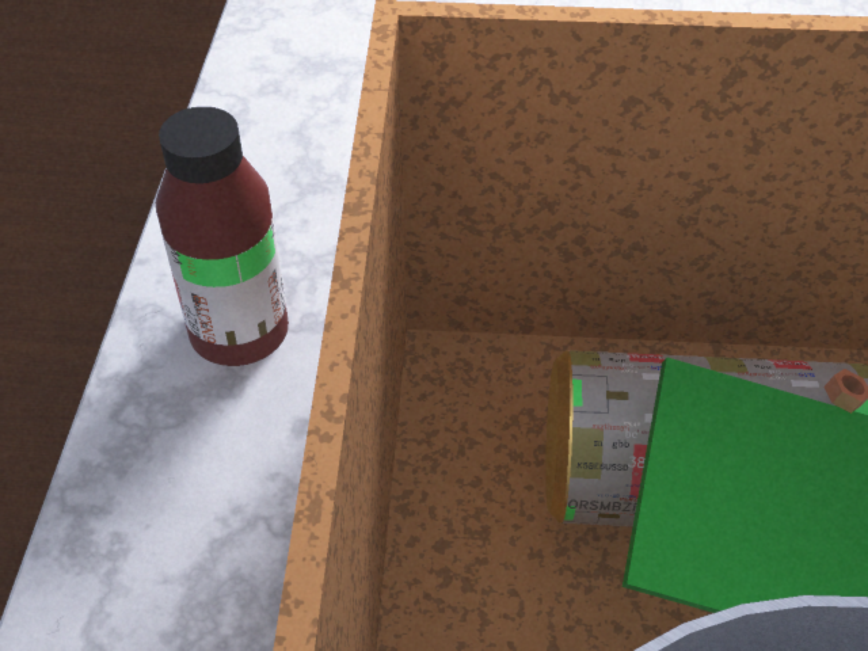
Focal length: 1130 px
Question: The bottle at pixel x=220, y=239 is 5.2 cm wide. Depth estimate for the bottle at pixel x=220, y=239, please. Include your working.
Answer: Physical size = 5.2 cm (your figure)
Edge pixels: (165, 249), (273, 222)
Size in the image = sqrt((273 - 165)**2 + (249 - 222)**2) = 111 px
Distance from the camera = focal length * physical size / size in the image = 1130 * 5.2 / 111 = 52.9 cm
